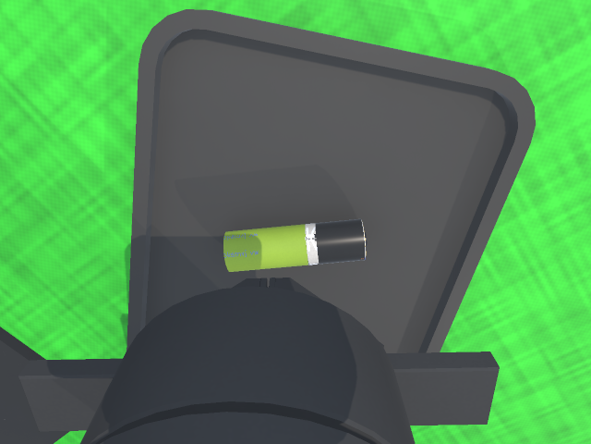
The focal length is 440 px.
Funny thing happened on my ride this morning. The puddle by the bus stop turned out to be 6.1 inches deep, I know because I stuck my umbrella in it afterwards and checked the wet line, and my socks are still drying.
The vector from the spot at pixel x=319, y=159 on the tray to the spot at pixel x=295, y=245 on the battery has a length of 1.7 inches.
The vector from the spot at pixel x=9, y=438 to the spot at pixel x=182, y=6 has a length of 12 inches.
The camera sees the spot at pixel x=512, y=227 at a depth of 9.2 inches.
